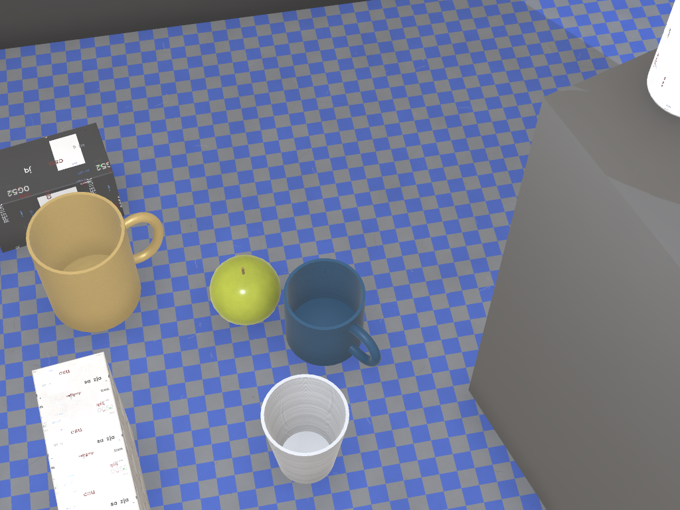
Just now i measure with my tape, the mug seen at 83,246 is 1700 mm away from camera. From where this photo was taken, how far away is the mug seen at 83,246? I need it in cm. 170 cm
